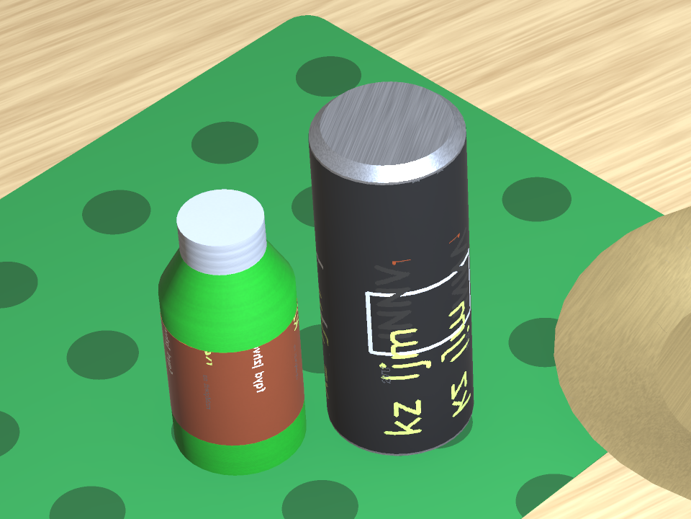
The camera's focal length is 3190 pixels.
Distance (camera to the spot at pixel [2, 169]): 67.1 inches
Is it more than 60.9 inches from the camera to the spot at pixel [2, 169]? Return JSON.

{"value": true}

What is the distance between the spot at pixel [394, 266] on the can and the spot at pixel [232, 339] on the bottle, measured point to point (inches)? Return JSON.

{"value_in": 3.3}

